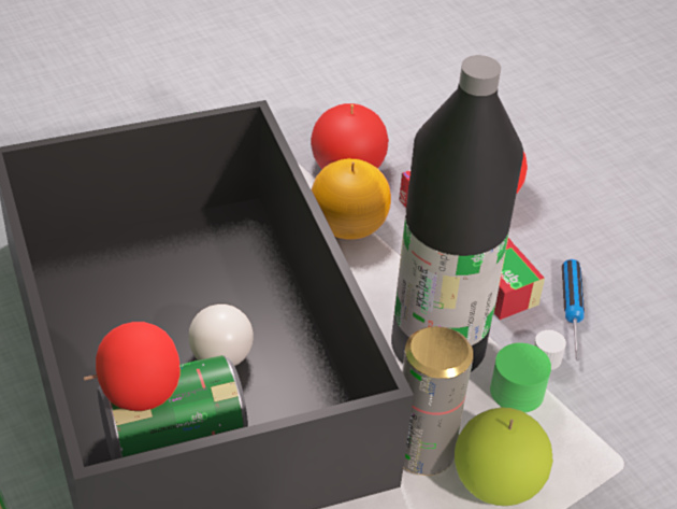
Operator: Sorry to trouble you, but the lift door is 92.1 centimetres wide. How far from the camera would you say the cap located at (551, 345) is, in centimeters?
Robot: 116.2 centimetres
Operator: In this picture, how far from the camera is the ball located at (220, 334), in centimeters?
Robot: 111.2 centimetres
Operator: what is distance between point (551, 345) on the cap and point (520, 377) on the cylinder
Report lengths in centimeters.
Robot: 6.3 centimetres
